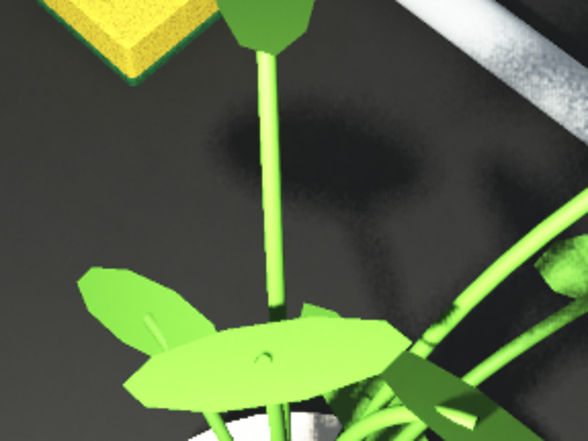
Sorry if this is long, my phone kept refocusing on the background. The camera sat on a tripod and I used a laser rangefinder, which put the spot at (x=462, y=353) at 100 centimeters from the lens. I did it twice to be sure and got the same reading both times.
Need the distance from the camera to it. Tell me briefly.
According to the information above, 100 centimeters.
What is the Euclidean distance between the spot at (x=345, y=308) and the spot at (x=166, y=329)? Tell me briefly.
34 centimeters
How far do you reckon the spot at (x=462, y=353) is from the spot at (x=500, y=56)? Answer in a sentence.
It comes to 17.2 centimeters.
